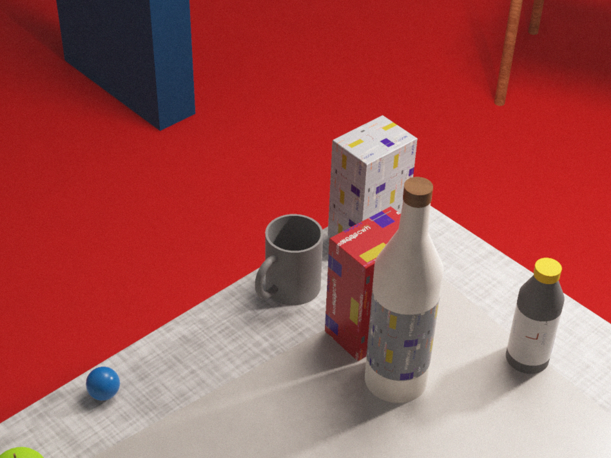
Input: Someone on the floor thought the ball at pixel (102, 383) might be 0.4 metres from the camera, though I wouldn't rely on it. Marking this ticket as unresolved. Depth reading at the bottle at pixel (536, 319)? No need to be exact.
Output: 1.3 metres.
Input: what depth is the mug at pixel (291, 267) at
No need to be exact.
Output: 1.4 metres.
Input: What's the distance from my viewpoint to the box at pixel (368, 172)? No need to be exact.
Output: 1.4 metres.
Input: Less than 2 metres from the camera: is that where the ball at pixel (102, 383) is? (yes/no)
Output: Yes.
